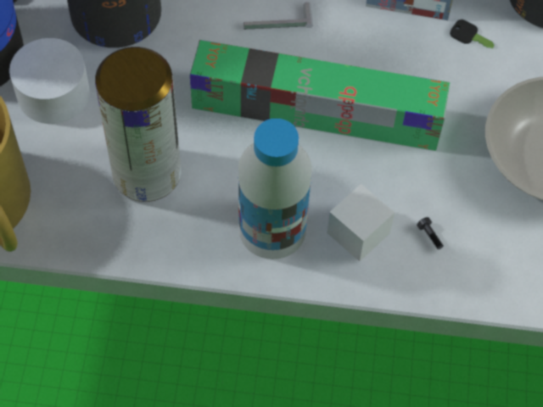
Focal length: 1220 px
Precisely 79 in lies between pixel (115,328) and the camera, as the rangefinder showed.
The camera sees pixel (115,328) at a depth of 79 in.
